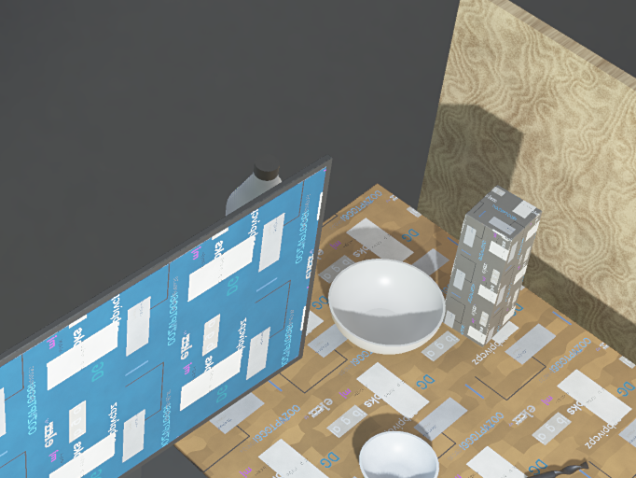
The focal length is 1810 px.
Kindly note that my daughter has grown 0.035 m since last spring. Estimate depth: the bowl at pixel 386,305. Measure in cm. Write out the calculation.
Physical size ≈ 15.2 cm
Edges: (329, 292), (442, 320)
Apparent size = sqrt((442 - 329)^2 + (320 - 292)^2) = 116 px
Distance = focal length * physical size / apparent size = 1810 * 15.2 / 116 = 237.2 cm
